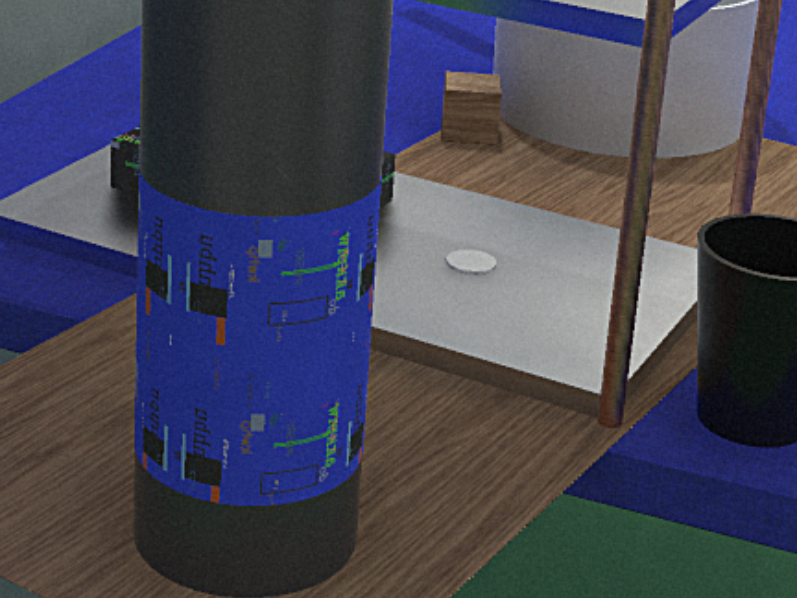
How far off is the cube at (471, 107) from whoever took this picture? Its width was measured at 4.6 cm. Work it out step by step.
Actual span ≈ 4.6 cm (given)
Endpoints: (444, 106), (499, 110)
Apparent span = √((499 − 444)² + (110 − 106)²) = 55 px
Focal length ≈ 1840 px
Depth = focal length × actual span ÷ apparent span = 1840 × 4.6 ÷ 55 = 153.9 cm
